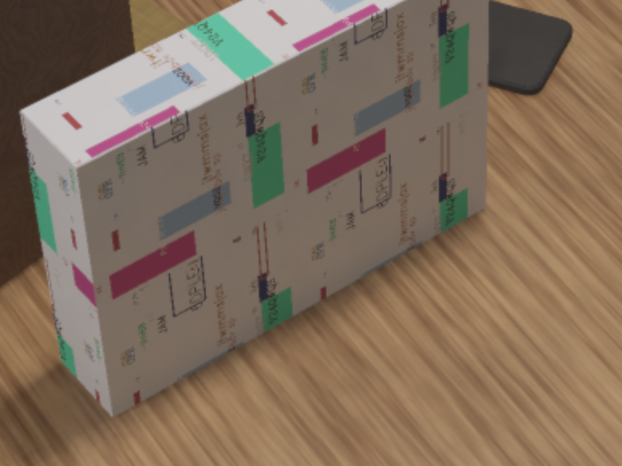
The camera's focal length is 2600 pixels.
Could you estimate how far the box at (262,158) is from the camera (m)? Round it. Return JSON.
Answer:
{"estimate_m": 1.4}
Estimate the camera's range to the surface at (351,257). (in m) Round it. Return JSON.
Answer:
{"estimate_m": 1.5}
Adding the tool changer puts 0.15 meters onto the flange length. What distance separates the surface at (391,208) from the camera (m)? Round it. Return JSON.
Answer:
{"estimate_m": 1.5}
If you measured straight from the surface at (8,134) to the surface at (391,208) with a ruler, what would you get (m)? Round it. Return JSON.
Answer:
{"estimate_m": 0.2}
